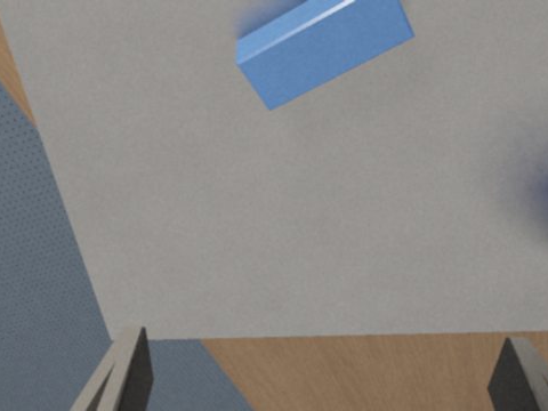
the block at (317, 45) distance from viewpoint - 0.273 meters
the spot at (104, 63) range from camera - 0.308 meters
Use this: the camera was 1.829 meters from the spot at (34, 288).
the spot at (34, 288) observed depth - 1.829 meters
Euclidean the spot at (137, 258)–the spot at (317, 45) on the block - 0.222 meters
